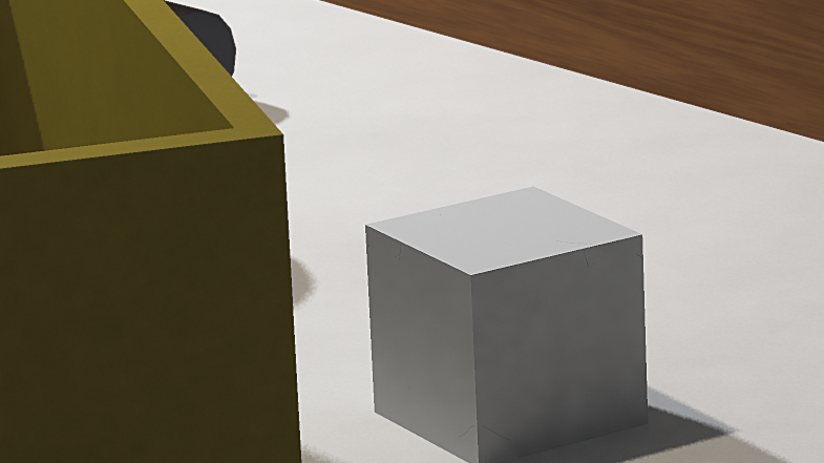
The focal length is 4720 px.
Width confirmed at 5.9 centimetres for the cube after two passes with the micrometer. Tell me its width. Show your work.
Actual size ~ 5.9 cm (from the question)
Answer: 5.9 cm
